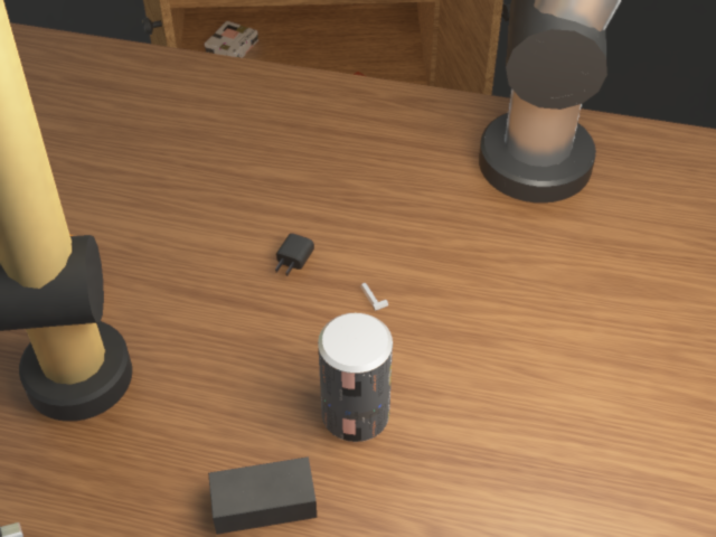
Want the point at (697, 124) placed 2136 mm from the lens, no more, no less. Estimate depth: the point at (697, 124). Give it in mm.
Approximately 2423 mm.
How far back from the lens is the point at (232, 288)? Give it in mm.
Approximately 1105 mm.
